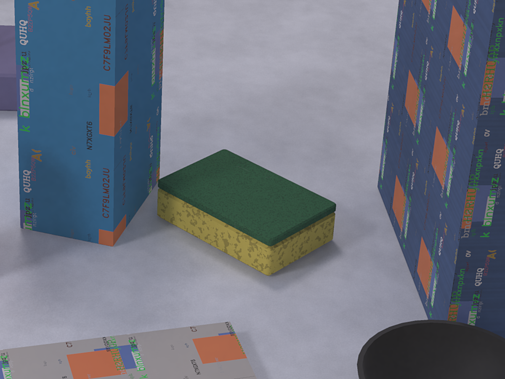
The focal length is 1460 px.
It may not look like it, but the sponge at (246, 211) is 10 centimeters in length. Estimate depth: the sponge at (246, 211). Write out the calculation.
Physical size ≈ 10.0 cm, as given
Opposite edges: (170, 174), (317, 247)
Size in pixels = √((317 - 170)² + (247 - 174)²) = 164 px
Depth = focal length × physical size / size in pixels = 1460 × 10.0 / 164 = 89.0 cm
